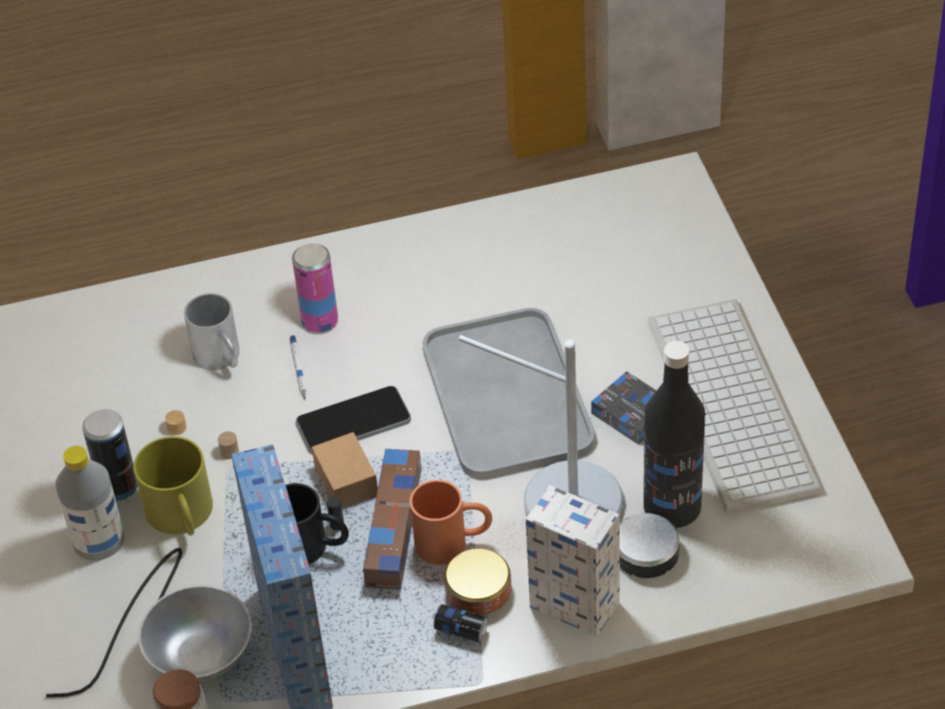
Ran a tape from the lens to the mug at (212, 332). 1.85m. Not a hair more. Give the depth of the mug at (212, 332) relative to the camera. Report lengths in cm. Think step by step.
Depth ≈ 185.0 cm (as stated)
Answer: 185.0 cm
